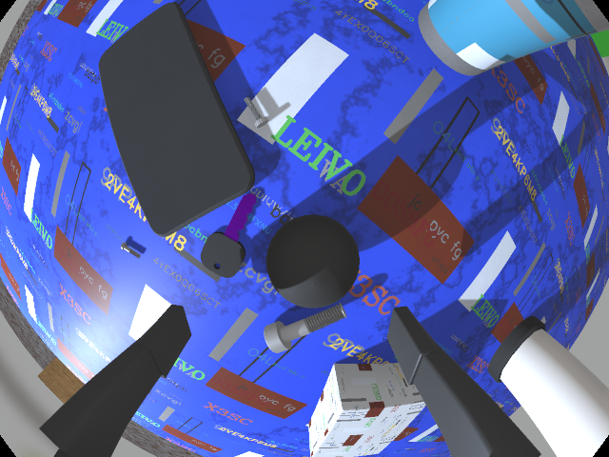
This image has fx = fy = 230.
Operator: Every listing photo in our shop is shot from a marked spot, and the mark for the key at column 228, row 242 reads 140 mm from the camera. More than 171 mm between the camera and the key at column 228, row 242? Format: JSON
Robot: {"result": false}
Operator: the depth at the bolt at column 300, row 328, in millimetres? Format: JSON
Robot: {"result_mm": 144}
